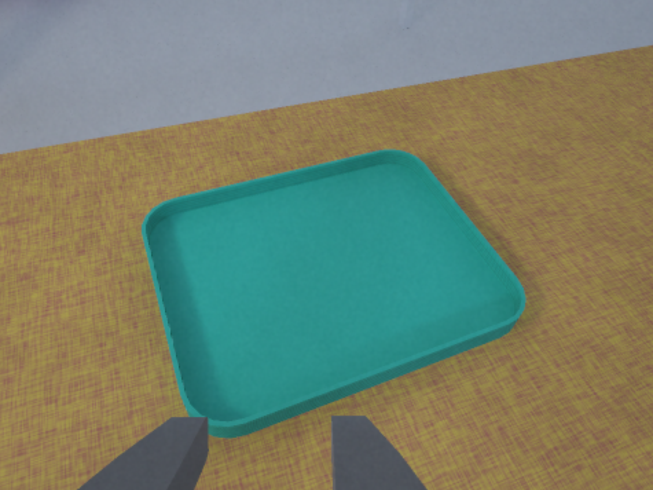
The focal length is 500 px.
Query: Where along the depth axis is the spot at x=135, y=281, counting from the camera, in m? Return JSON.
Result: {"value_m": 0.39}
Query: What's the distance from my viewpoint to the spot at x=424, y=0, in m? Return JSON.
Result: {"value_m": 2.393}
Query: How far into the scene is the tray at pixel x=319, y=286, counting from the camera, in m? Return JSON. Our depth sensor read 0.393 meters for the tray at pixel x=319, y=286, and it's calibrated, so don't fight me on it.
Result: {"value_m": 0.393}
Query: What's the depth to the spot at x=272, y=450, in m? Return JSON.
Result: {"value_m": 0.314}
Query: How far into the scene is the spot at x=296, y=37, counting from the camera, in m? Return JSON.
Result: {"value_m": 2.095}
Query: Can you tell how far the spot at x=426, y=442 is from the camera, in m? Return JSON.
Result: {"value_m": 0.323}
